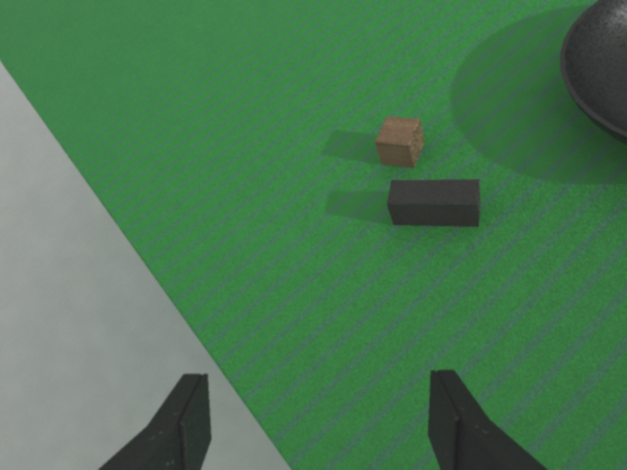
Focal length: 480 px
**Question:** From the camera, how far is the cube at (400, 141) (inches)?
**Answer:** Around 12.8 inches

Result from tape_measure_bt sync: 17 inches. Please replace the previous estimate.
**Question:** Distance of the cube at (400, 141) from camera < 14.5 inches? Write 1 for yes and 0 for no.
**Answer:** 0

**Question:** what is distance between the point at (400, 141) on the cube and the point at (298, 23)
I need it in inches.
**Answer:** Around 12.4 inches

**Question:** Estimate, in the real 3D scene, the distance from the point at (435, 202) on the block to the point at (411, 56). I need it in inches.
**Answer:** Around 9.4 inches

